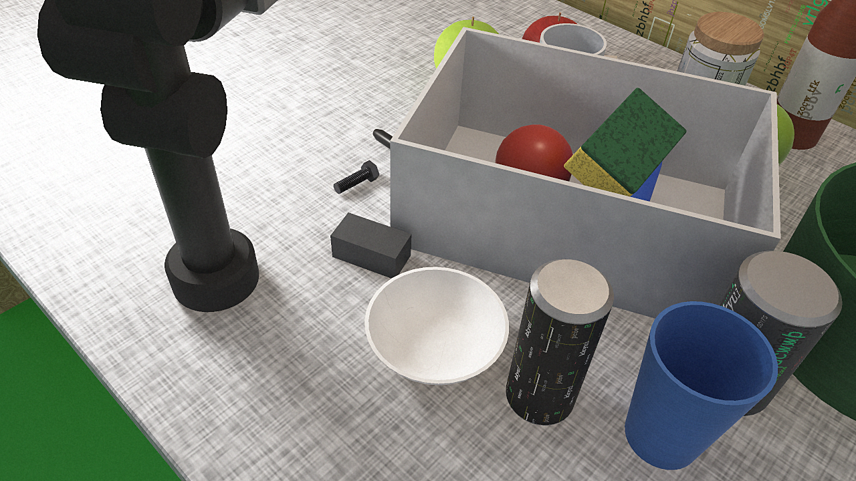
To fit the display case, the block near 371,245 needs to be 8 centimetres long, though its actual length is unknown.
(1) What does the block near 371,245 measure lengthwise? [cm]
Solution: Approximately 7 centimetres.
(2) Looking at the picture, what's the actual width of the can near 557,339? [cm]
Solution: 5 centimetres
